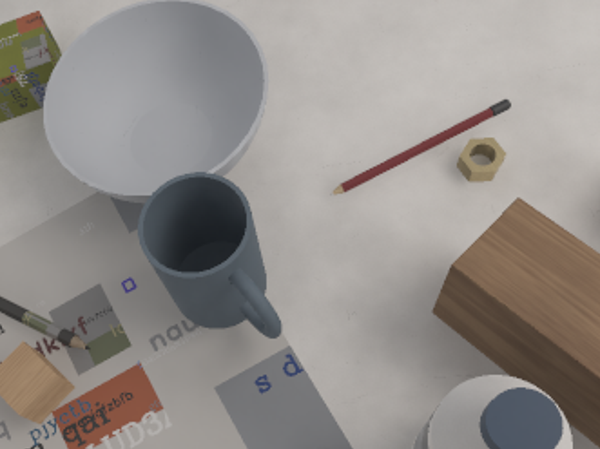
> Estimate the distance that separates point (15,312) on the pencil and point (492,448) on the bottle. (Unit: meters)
Approx. 0.334m.
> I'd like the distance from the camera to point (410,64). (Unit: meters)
Approx. 0.561m.
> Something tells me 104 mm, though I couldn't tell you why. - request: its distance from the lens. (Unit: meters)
Approx. 0.561m.
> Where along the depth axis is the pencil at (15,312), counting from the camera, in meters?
Approx. 0.477m.
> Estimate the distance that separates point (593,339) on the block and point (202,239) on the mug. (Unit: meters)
Approx. 0.248m.
